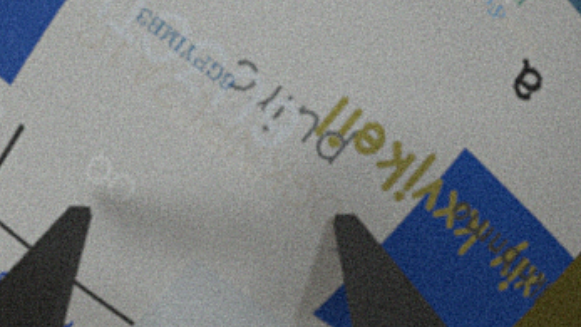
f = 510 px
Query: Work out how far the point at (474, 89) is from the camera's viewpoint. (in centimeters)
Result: Approx. 13.4 cm
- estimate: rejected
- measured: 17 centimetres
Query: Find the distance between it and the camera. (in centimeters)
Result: 17 cm
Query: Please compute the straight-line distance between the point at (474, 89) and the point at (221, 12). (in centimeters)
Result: Approx. 9 cm
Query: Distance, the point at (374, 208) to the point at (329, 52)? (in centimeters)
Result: Approx. 5.7 cm
